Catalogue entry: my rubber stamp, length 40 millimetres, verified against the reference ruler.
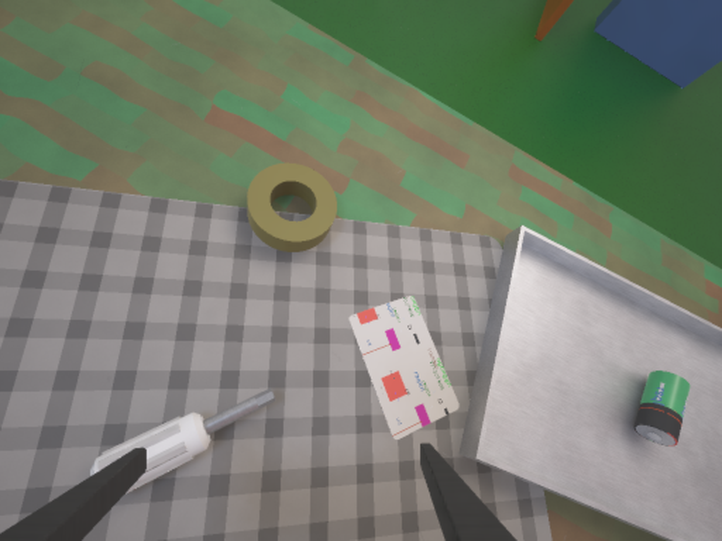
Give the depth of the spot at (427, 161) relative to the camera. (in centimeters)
31.9 cm

